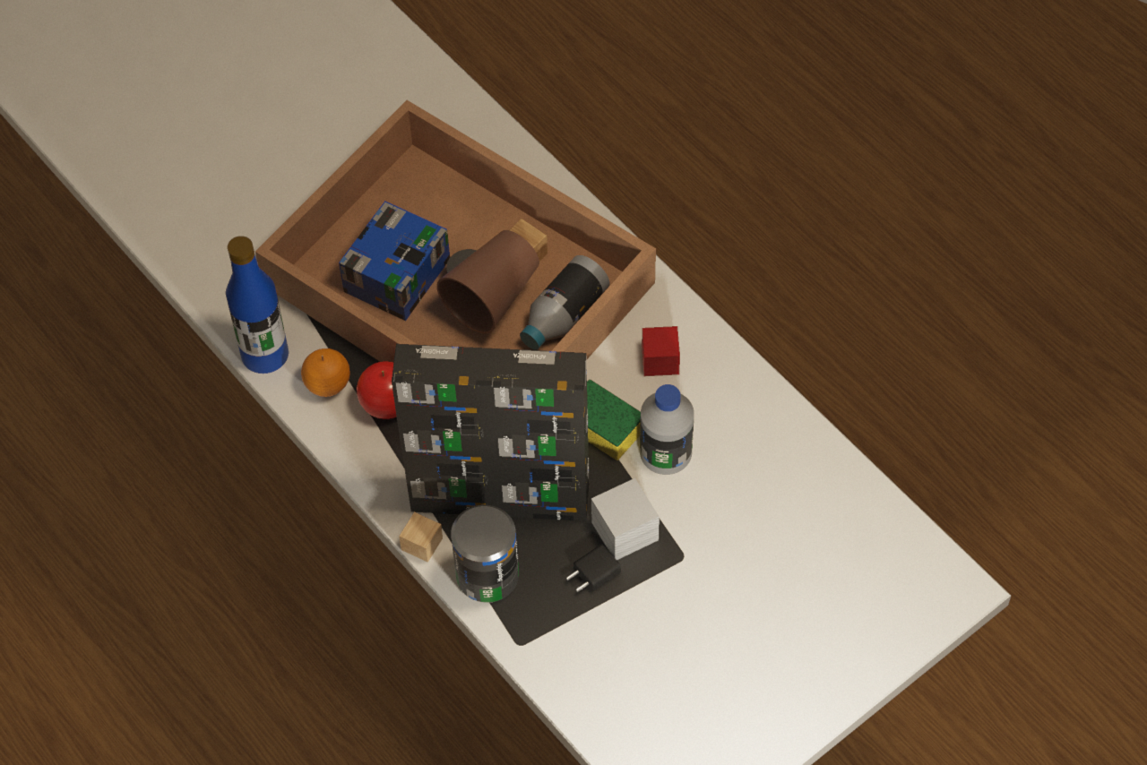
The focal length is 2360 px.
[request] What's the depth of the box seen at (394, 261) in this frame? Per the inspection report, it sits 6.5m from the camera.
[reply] 6.5m.
